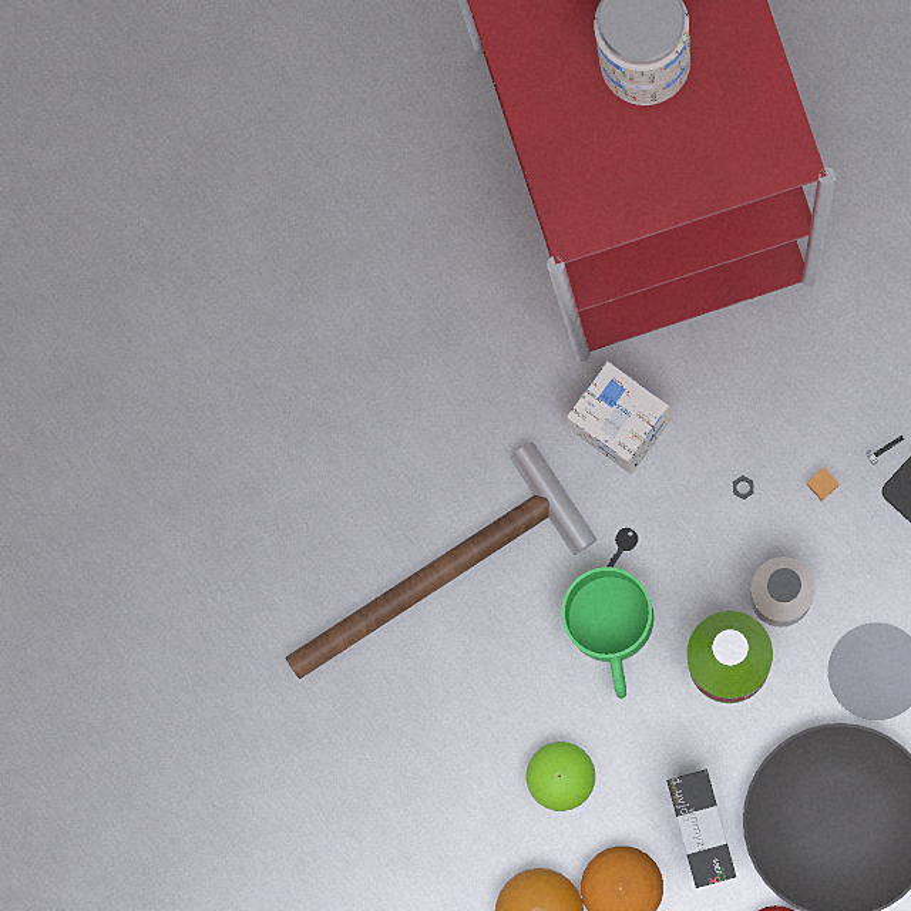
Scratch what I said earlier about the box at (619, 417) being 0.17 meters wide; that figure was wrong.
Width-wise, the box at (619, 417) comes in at 0.08 meters.
